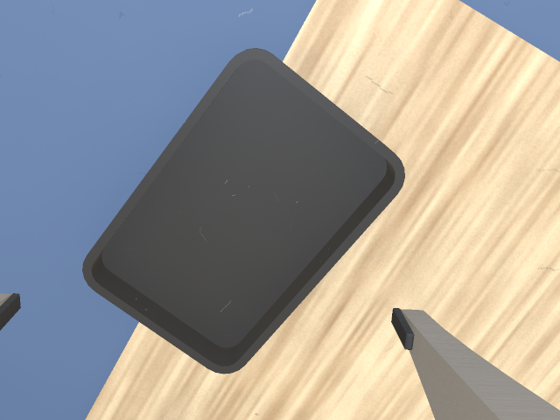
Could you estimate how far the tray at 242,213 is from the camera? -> ~213 mm
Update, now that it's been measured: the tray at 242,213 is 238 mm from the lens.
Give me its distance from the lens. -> 238 mm
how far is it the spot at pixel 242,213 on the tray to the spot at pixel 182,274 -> ~39 mm
